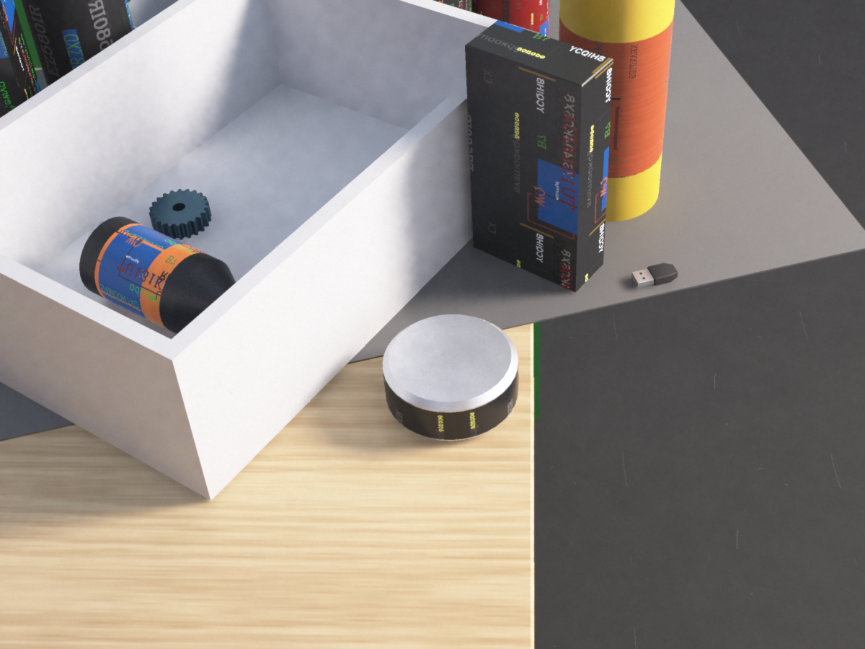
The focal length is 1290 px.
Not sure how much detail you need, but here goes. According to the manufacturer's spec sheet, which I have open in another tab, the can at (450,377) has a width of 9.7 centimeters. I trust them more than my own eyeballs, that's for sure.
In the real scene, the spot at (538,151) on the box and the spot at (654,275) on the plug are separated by 15.1 centimeters, point to point.
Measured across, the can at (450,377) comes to 9.7 centimeters.
